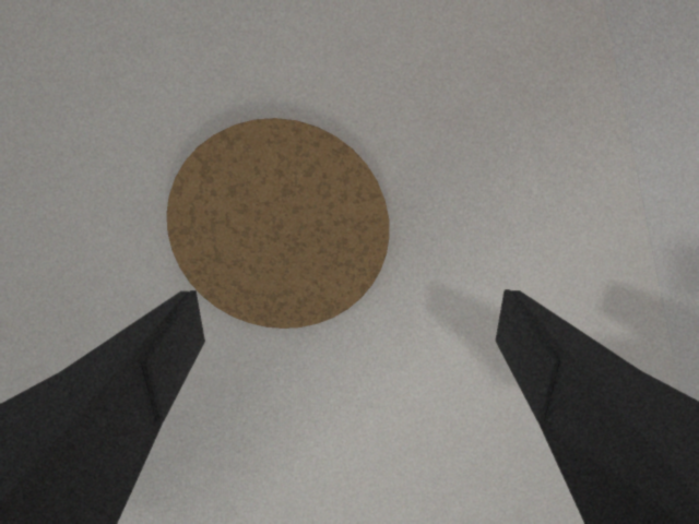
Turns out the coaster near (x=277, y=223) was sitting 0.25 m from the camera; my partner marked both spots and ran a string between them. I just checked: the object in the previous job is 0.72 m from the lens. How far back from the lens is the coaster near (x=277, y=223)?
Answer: 0.25 m
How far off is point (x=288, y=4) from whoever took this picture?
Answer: 0.21 m
